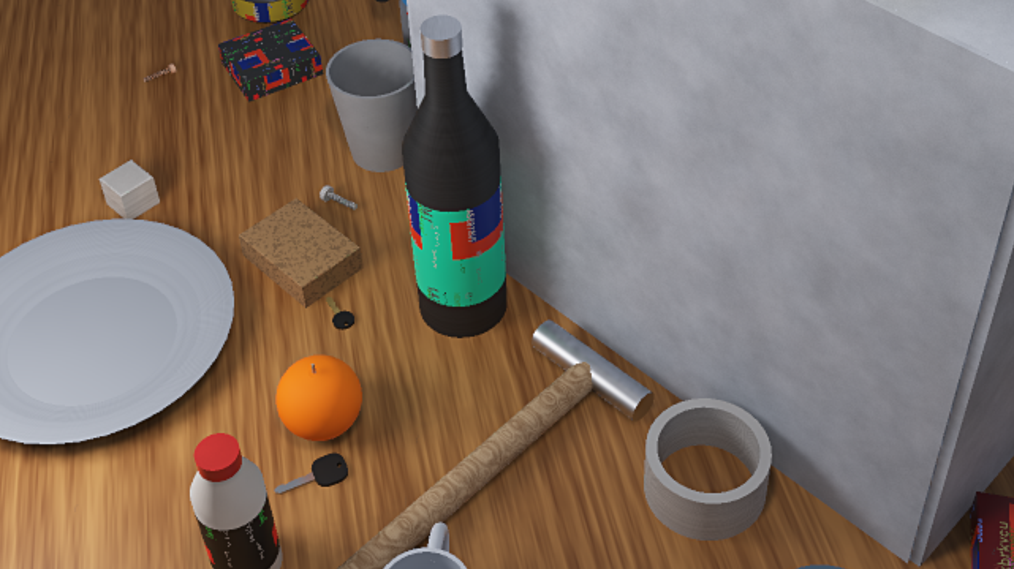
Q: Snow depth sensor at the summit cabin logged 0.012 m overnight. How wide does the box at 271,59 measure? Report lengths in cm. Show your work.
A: Depth: about 142.6 cm
Opposite edges: (230, 74), (310, 44)
Size in the image = sqrt((310 - 230)^2 + (74 - 44)^2) = 85 px
Focal length: about 1400 px
Physical size = depth * size in the image / focal length = 142.6 * 85 / 1400 = 8.7 cm
